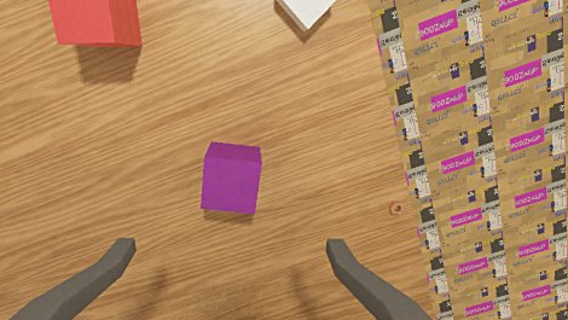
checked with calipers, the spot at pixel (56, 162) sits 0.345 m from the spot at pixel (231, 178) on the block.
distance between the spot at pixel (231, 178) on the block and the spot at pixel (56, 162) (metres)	0.345
